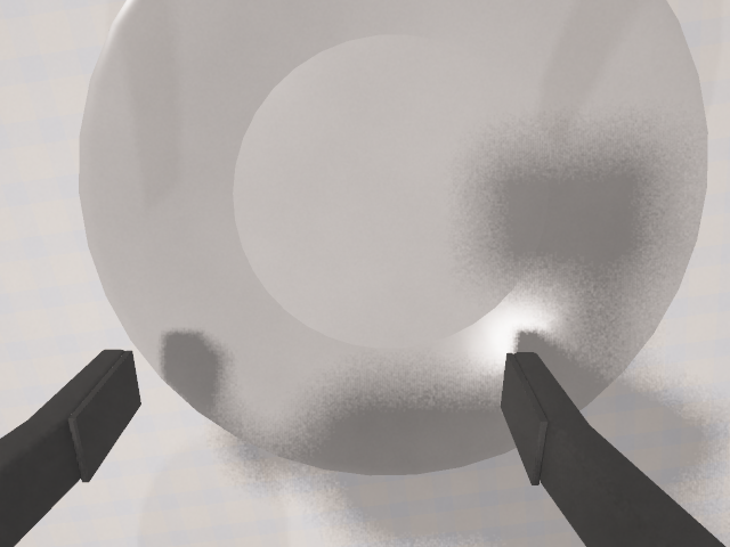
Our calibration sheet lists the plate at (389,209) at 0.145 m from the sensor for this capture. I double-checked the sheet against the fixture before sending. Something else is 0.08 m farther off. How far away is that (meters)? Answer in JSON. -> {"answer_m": 0.225}
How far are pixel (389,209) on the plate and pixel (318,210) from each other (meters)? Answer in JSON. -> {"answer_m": 0.019}
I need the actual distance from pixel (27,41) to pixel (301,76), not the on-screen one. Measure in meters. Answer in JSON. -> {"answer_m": 0.069}
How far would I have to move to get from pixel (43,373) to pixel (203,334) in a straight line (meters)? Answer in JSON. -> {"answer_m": 0.058}
